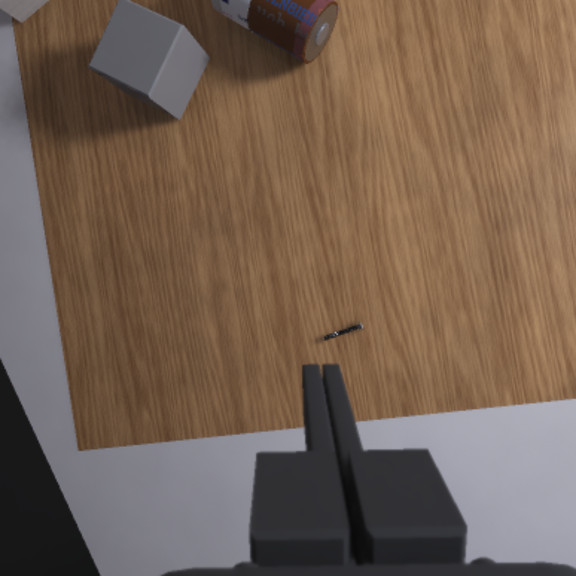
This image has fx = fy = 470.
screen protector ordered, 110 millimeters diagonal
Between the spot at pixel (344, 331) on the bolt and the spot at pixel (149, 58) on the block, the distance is 177 millimeters.
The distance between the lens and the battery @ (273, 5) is 232 millimeters.
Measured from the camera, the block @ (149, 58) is 237 millimeters away.
